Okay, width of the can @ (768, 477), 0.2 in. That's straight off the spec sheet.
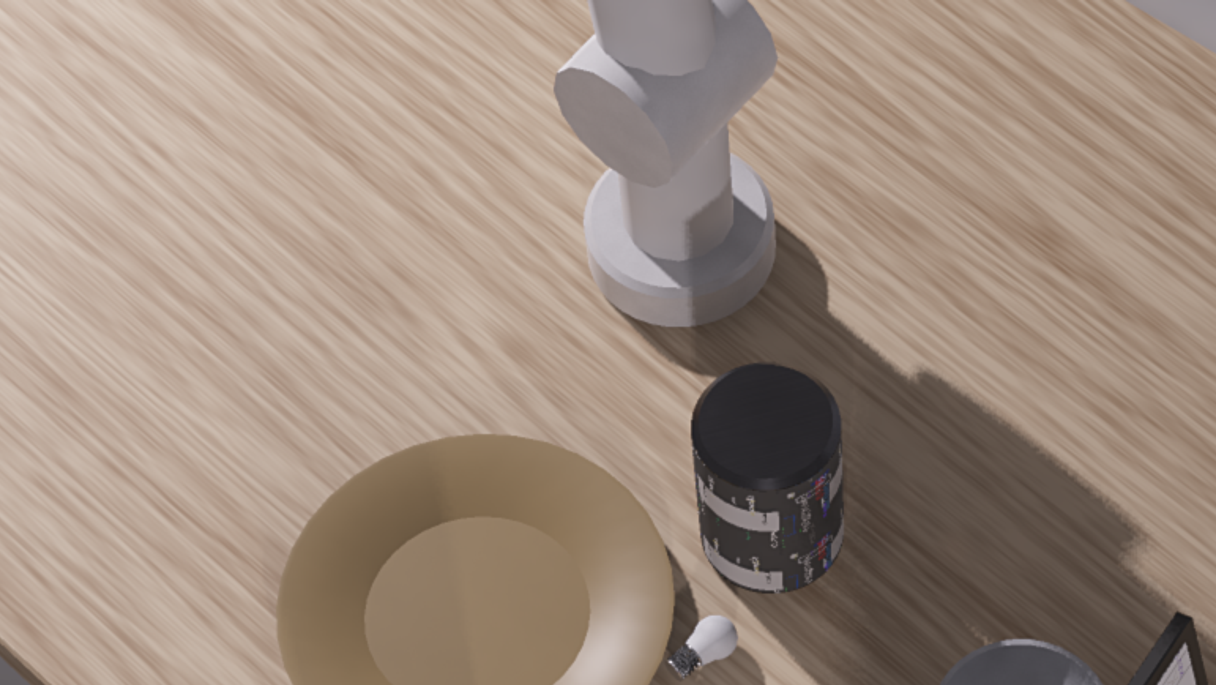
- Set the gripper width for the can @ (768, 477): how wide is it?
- That 0.2 in doesn't fit this picture. I'd estimate 0.2 ft.
